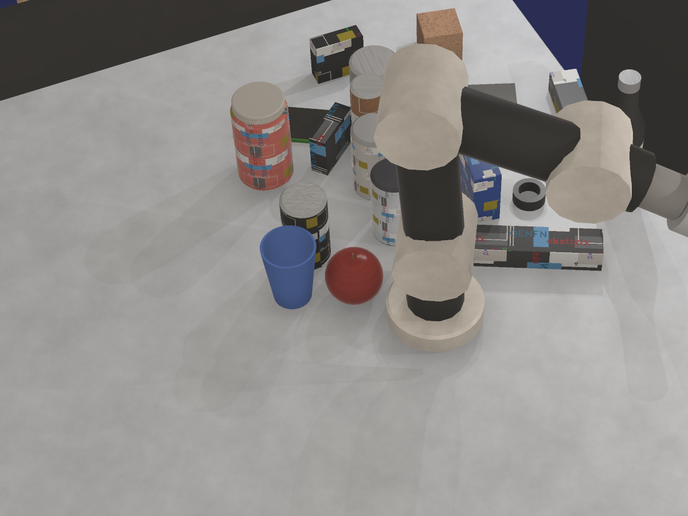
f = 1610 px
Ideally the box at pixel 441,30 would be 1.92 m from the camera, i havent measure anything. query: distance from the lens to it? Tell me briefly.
2.51 m or so.
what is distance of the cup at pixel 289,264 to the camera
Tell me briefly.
About 2.25 m from the camera.
